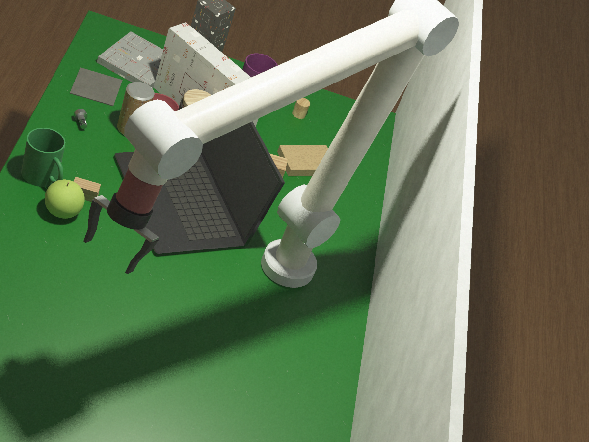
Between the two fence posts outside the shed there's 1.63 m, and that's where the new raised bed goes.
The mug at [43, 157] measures 0.08 m across.
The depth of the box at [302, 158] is 2.82 m.
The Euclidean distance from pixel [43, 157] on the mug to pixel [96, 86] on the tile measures 0.4 m.
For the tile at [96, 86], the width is 0.11 m.
